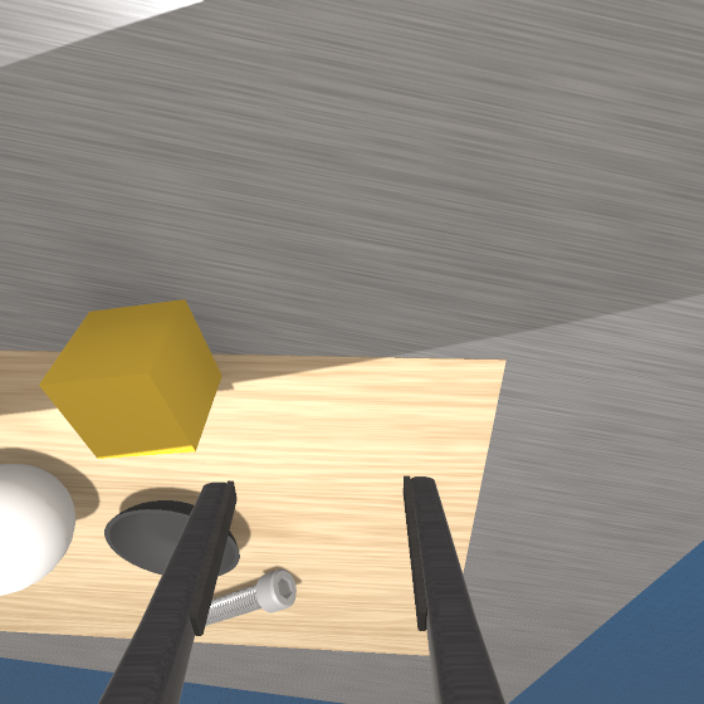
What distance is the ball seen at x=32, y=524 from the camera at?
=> 0.273 metres
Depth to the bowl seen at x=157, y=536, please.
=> 0.346 metres
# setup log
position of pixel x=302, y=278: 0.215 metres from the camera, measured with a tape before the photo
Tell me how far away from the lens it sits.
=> 0.215 metres
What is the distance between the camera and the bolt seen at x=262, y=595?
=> 0.359 metres
